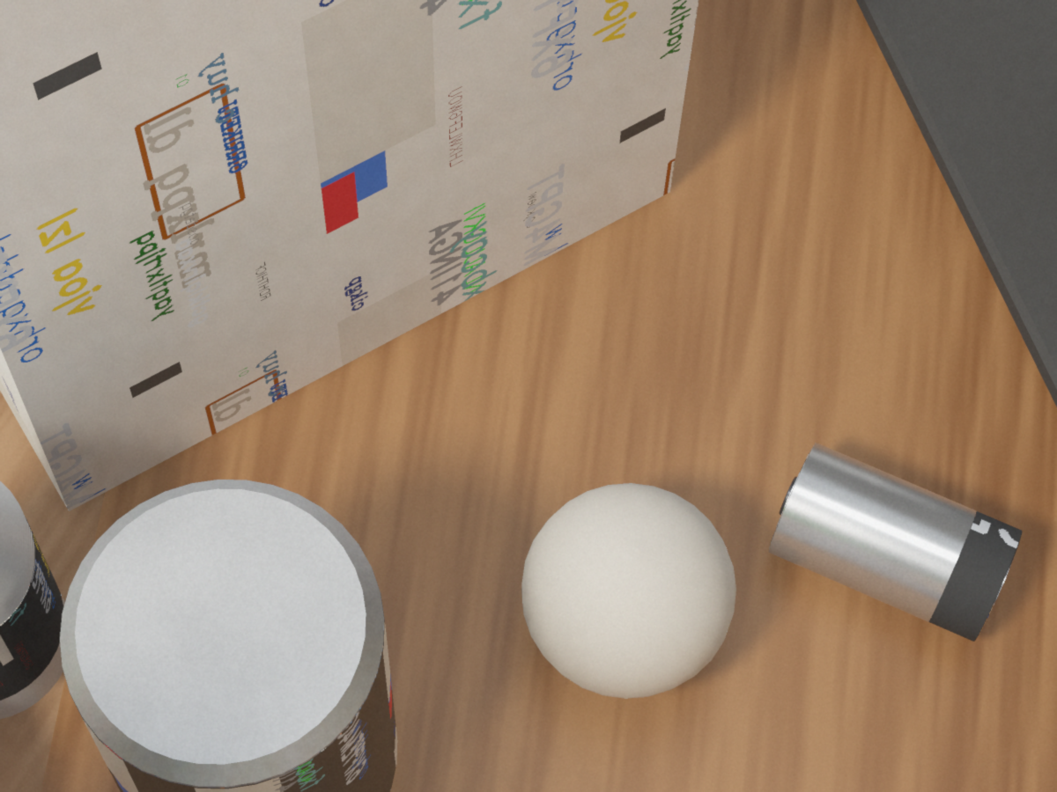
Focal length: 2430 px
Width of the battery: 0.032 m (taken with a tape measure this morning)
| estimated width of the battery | 0.032 m. |
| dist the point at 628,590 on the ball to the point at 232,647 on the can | 0.112 m. |
